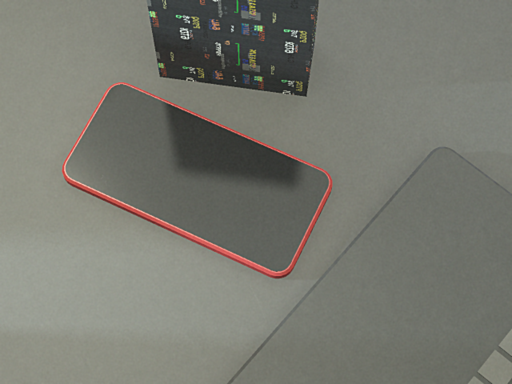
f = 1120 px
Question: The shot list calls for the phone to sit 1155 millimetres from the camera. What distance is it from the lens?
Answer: Roughly 646 millimetres.

